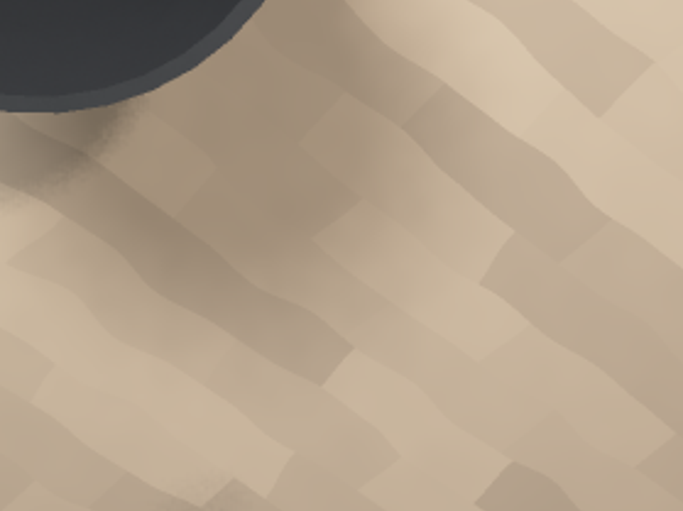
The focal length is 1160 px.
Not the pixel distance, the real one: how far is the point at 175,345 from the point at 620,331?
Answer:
13.3 cm
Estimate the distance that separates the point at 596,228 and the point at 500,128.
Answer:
4.3 cm
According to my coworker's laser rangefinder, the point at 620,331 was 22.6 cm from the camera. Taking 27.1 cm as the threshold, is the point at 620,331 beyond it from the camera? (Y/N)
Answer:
N
